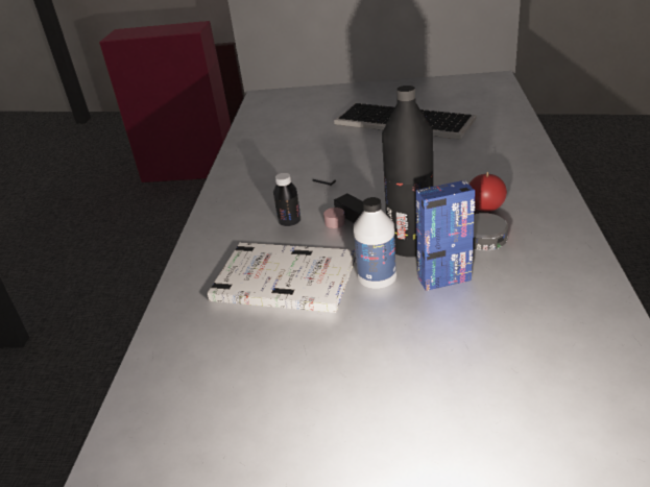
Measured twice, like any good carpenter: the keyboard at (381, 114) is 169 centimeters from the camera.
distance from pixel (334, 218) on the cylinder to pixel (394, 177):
22 centimeters
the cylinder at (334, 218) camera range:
125 centimeters
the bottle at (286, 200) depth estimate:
126 centimeters
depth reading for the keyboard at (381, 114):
169 centimeters
